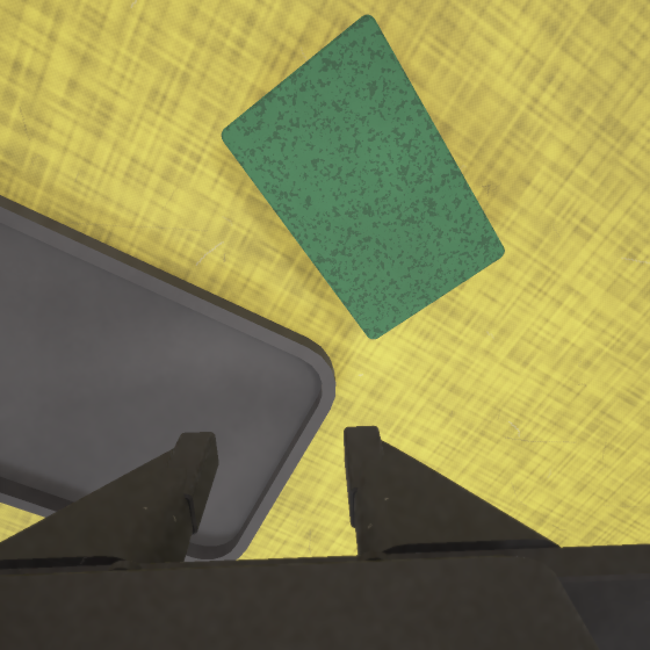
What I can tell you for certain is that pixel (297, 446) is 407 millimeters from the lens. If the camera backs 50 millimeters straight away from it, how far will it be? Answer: 457 millimeters
